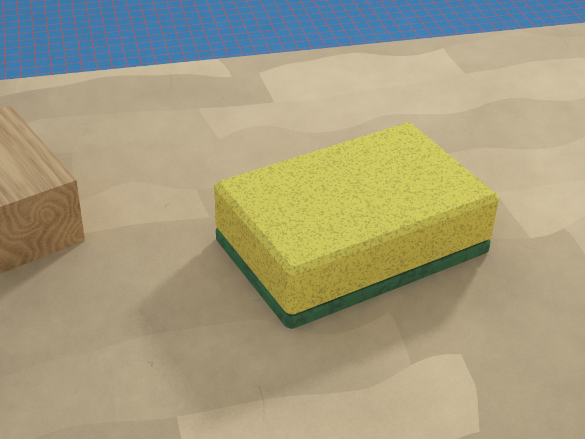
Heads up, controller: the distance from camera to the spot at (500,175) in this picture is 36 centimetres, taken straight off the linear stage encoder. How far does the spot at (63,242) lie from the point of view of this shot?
32 centimetres

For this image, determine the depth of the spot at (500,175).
36 centimetres

